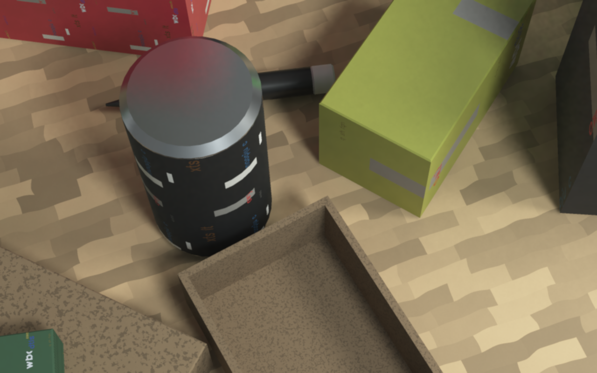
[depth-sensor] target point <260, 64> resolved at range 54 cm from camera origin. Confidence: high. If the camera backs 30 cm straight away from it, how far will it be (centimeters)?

84 cm

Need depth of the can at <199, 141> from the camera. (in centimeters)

approximately 40.3 cm

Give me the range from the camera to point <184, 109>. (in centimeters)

approximately 41 cm

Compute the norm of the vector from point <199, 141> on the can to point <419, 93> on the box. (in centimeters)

approximately 11.1 cm

